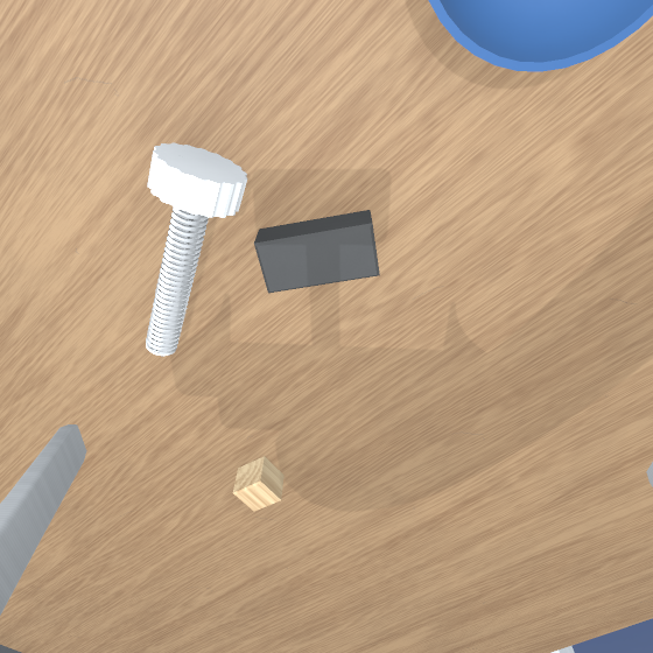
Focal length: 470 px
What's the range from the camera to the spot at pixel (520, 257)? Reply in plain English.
Roughly 9.3 in from the viewpoint.
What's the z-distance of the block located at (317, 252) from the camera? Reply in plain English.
The depth is 8.4 in.
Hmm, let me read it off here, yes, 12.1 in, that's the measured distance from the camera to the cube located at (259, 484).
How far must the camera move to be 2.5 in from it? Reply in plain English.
It works out to 9.6 in.
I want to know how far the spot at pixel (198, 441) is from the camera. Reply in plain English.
The depth is 12.6 in.
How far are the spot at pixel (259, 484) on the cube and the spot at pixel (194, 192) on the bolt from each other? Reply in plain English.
Straight line: 7.7 in.
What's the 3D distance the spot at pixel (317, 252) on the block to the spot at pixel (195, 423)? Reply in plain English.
6.2 in
